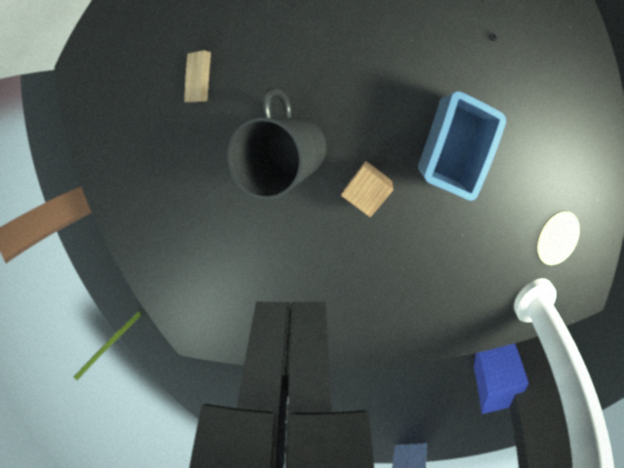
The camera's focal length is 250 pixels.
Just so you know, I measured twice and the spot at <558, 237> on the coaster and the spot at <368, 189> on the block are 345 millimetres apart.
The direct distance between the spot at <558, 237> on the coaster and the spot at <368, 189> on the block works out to 345 millimetres.
